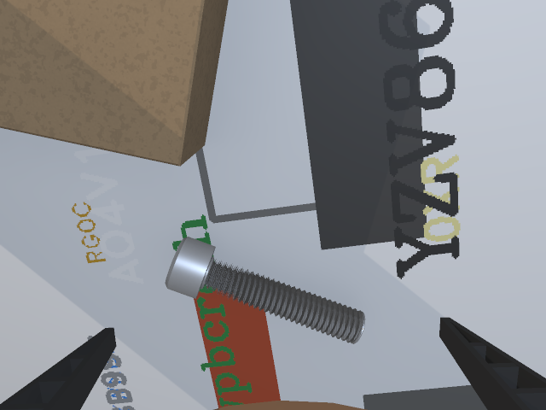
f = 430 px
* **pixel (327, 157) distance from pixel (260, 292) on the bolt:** 7 centimetres.
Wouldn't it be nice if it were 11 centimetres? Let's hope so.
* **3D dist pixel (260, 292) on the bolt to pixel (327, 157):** 7 centimetres.
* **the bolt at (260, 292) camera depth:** 19 centimetres.
